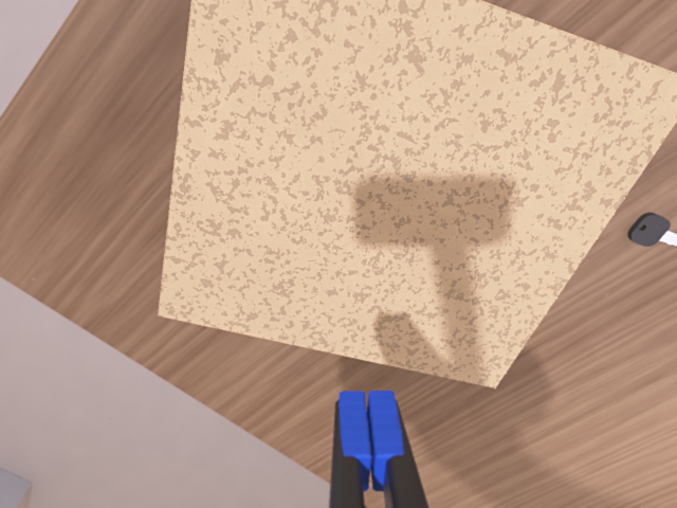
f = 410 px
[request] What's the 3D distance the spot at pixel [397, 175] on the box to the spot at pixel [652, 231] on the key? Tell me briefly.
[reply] 189 mm
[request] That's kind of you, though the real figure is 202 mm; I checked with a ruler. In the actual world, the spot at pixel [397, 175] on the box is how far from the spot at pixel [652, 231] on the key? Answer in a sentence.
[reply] It comes to 202 mm.
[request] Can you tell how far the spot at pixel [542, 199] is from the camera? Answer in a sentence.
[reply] It's 178 mm away.
